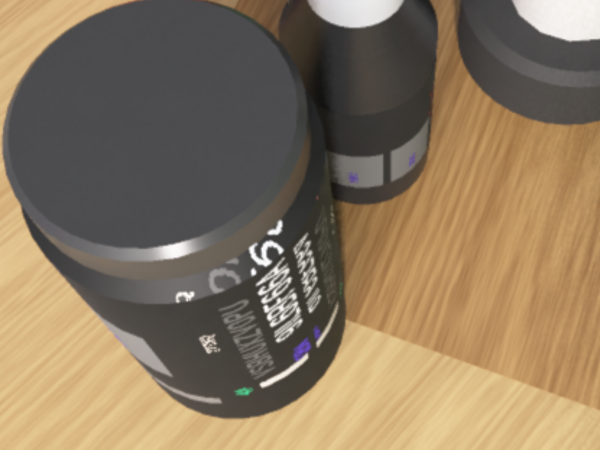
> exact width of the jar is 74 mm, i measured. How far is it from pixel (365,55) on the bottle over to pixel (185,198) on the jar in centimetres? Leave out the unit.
10.7
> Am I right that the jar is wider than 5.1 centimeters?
yes
